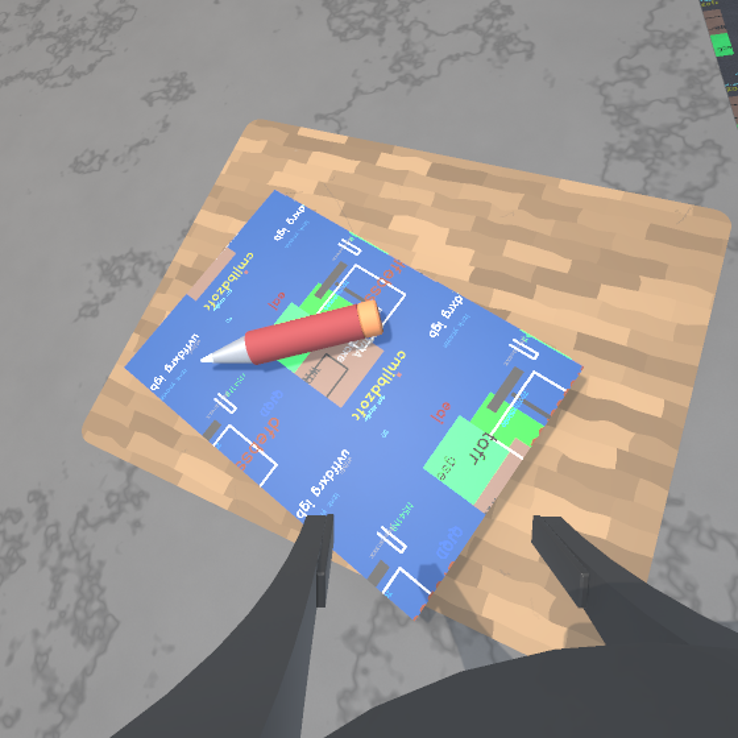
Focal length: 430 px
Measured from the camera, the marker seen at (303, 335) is 0.219 m away.
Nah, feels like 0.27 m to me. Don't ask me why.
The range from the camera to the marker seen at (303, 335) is 0.219 m.
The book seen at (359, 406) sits 0.222 m from the camera.
